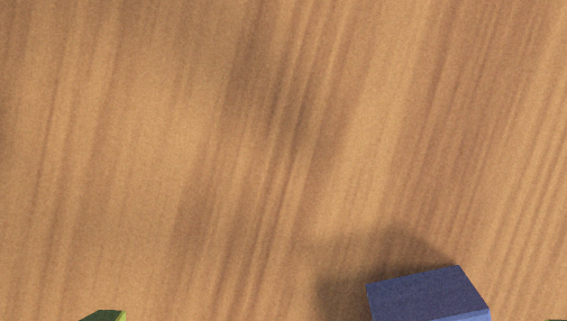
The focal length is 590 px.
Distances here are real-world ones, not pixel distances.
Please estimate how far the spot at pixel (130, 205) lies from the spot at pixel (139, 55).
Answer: 40 mm
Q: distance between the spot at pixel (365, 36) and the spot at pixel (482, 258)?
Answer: 70 mm
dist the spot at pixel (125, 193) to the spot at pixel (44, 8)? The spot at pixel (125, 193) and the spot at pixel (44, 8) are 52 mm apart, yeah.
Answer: 52 mm
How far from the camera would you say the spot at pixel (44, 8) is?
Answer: 150 mm
